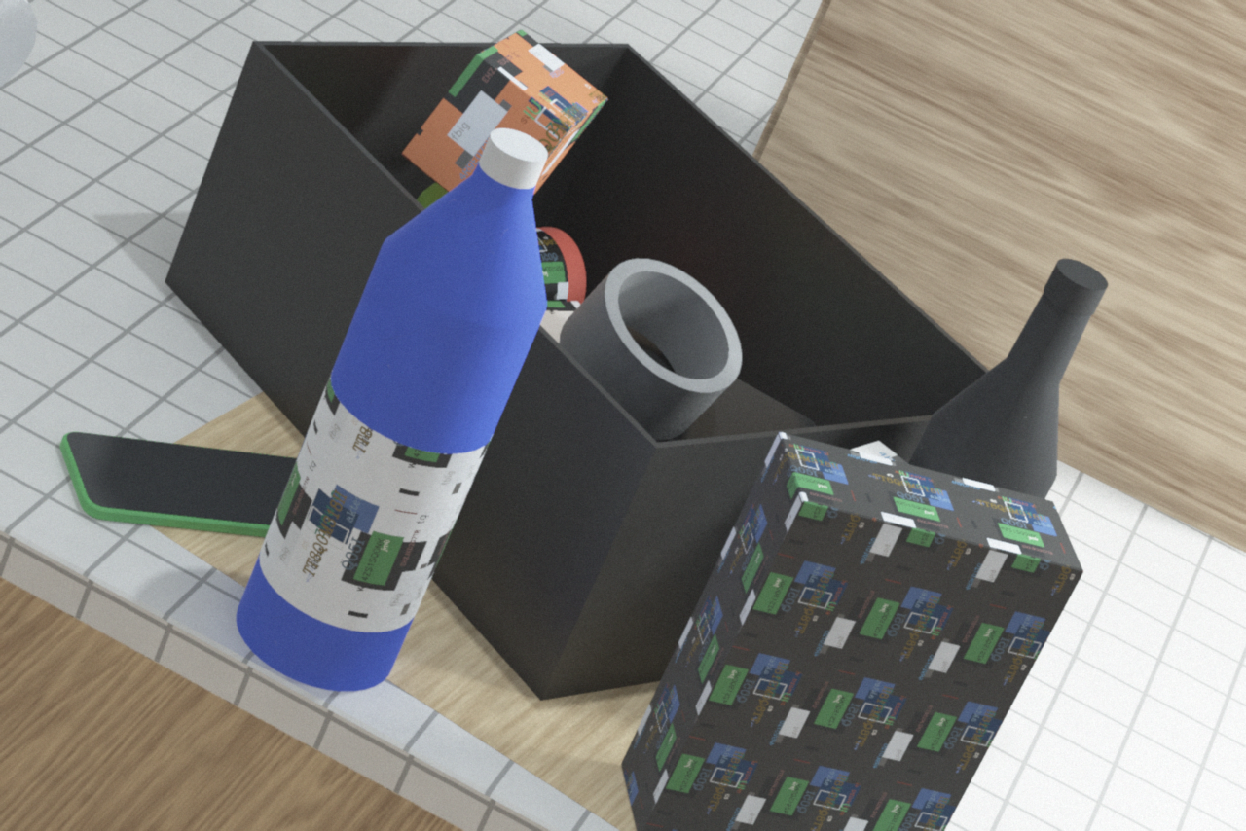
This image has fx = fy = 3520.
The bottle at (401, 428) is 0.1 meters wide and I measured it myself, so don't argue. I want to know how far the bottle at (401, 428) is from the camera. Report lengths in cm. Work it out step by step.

True size = 10.0 cm, as given
Edges: (331, 373), (489, 440)
Size in the image = √((489 - 331)² + (440 - 373)²) = 172 px
Distance from the camera = focal length · true size / size in the image = 3520 · 10.0 / 172 = 204.7 cm
